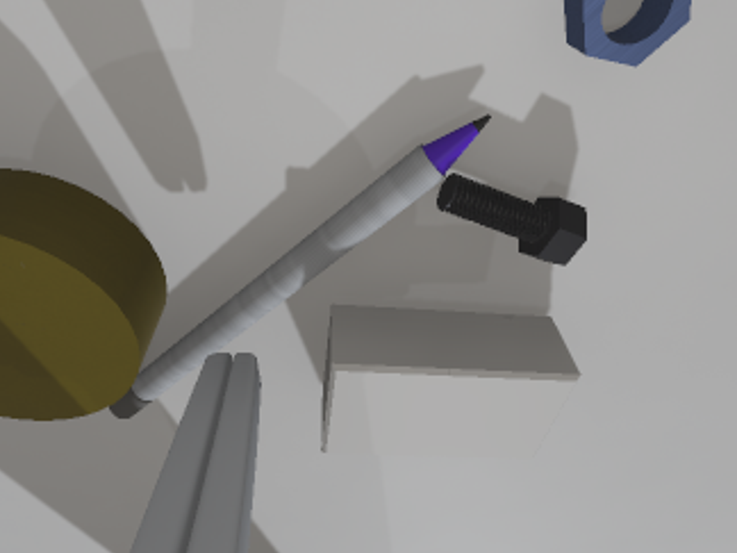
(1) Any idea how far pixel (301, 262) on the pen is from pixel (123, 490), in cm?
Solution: approx. 12.1 centimetres
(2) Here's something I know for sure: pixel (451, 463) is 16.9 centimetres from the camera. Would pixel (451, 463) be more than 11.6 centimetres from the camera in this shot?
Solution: yes
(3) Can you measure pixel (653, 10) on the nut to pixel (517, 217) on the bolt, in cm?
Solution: approx. 4 centimetres
